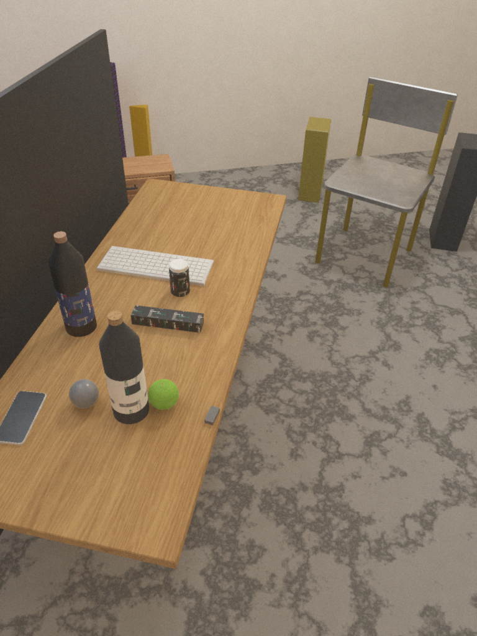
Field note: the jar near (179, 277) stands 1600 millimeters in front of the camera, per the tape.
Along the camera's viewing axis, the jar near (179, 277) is 1600 millimeters out.
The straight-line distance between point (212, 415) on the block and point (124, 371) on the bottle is 258 millimeters.
